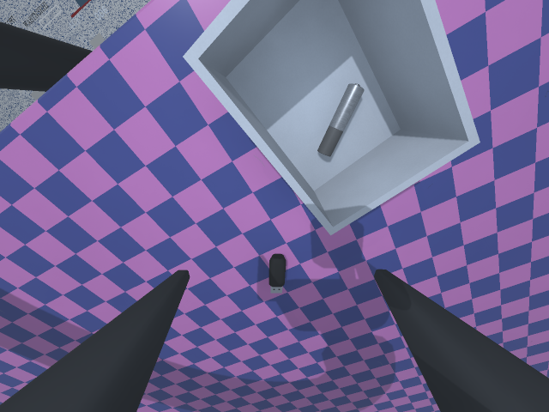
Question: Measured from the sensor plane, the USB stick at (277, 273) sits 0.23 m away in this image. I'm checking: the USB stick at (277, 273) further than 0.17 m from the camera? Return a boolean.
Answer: true

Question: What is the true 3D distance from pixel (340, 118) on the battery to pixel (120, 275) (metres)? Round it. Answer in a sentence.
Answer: I get 0.3 m.

